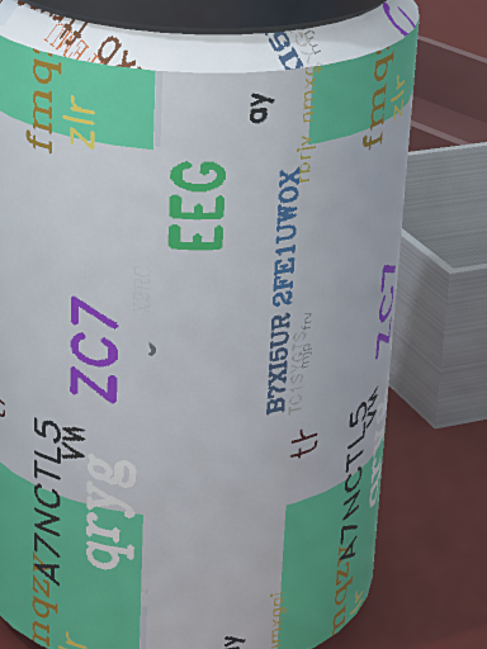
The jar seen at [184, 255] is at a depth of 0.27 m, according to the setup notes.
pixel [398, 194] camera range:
0.291 m
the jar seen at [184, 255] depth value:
0.27 m
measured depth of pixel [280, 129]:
0.264 m
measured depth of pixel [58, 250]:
0.275 m
